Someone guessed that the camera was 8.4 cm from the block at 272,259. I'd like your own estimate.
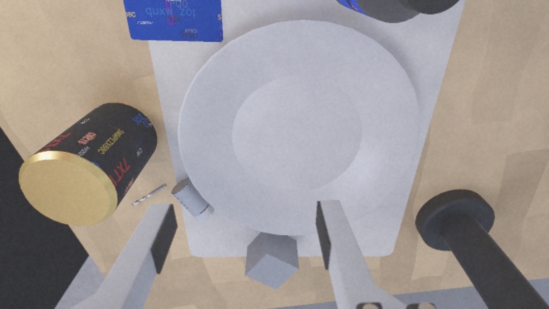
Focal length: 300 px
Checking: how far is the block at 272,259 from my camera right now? It's 36.5 cm away.
